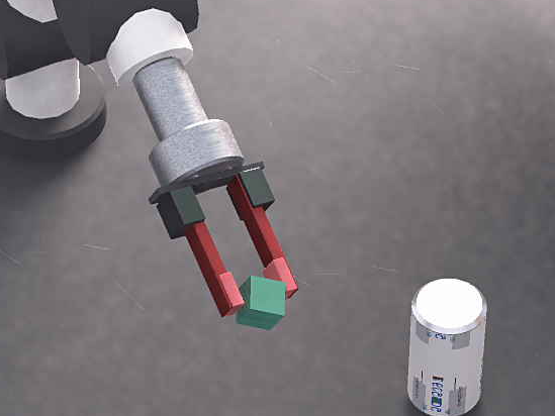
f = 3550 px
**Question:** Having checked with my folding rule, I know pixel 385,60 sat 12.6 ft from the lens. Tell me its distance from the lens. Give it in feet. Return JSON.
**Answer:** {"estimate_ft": 12.6}

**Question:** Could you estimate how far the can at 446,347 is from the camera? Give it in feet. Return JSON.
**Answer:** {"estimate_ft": 11.2}

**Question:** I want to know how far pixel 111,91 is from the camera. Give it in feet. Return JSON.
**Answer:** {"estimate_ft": 12.5}

